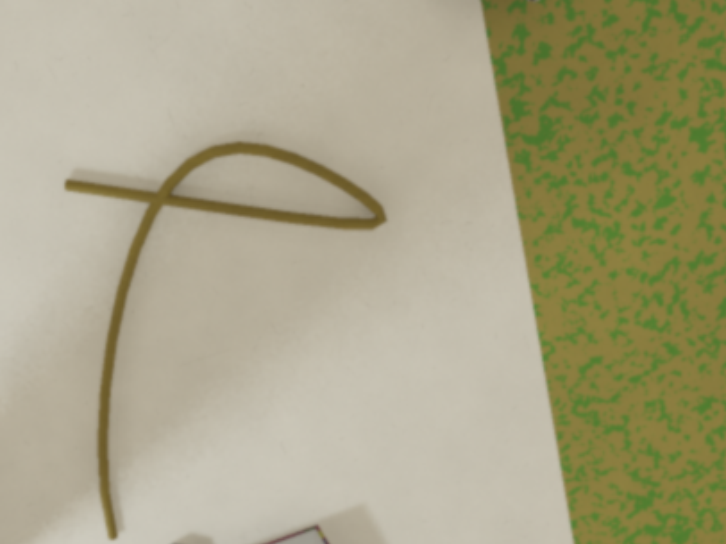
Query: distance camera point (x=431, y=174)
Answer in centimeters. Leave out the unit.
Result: 36.8
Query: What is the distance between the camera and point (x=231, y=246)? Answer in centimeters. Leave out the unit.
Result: 37.9
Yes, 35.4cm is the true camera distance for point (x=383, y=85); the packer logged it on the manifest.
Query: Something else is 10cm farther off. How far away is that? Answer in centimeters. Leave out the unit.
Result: 45.4
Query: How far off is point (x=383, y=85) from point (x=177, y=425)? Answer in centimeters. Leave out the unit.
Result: 19.7
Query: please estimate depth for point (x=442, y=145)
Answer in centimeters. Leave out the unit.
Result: 36.4
